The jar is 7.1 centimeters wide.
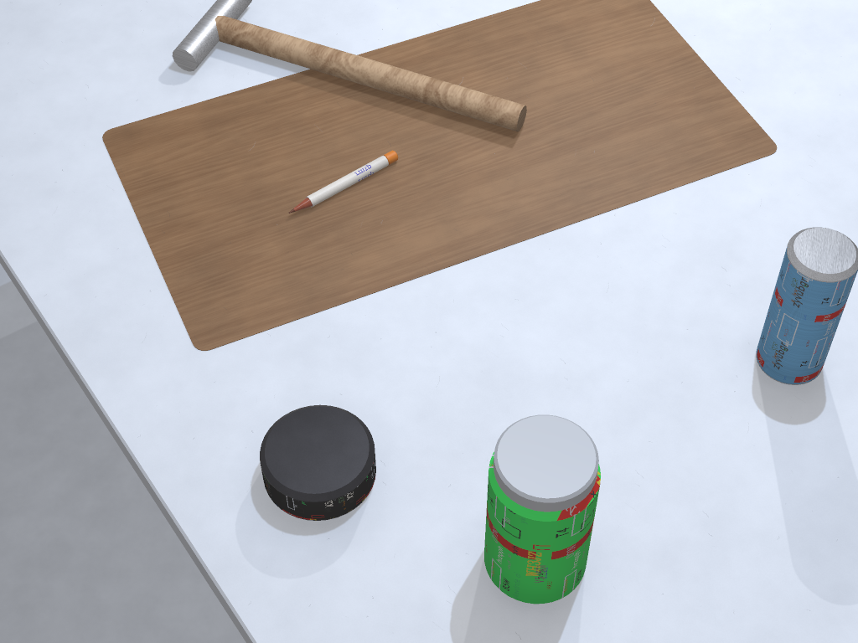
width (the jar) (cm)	7.1
